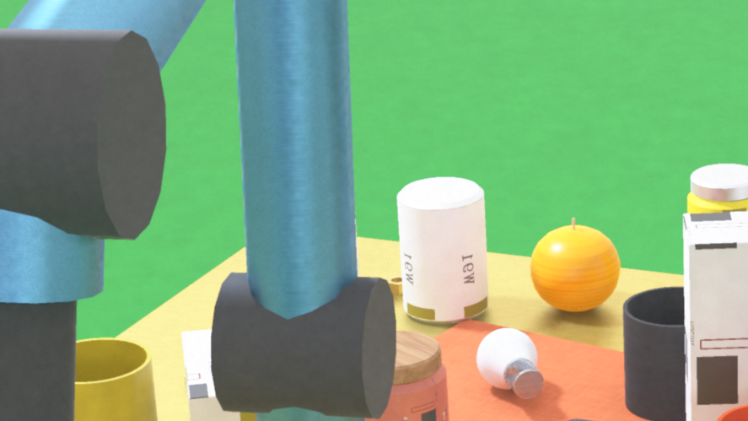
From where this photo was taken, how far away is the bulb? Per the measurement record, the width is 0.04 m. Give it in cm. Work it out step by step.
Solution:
Real span = 4.0 cm, as given
Edge pixels: (481, 372), (537, 358)
Span in pixels = √((537 - 481)² + (372 - 358)²) = 58 px
Focal length ≈ 2580 px
Depth = focal length · real span / span in pixels = 2580 · 4.0 / 58 = 177.9 cm
